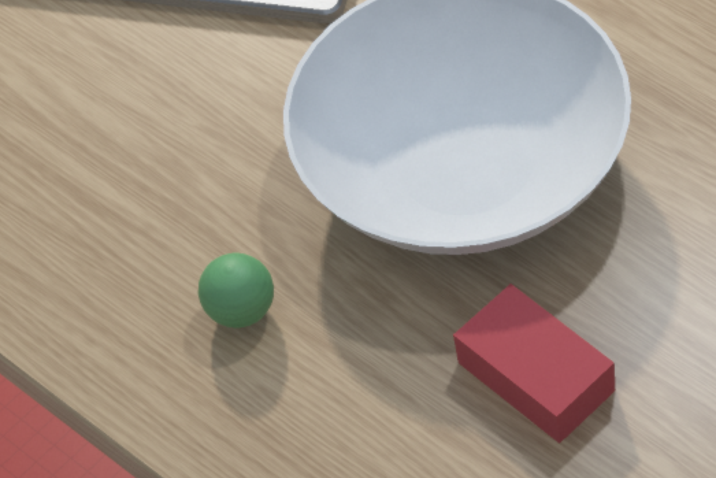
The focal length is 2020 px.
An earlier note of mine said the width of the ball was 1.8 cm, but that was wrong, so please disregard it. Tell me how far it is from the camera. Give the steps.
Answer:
Physical size: about 3.8 cm
Endpoints: (199, 290), (273, 290)
Apparent size = 273 - 199 = 74 px
Depth = focal length * physical size / apparent size = 2020 * 3.8 / 74 = 103.7 cm
